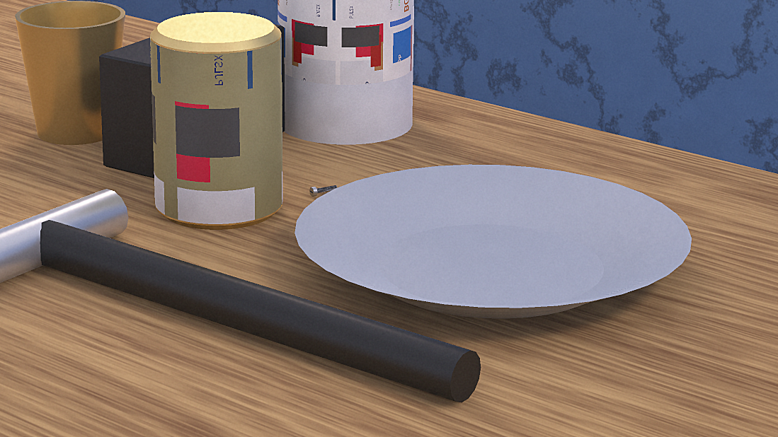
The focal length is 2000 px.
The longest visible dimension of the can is 12.5 cm.
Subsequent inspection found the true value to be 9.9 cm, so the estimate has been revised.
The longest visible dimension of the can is 9.9 cm.
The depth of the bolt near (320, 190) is 93.7 cm.
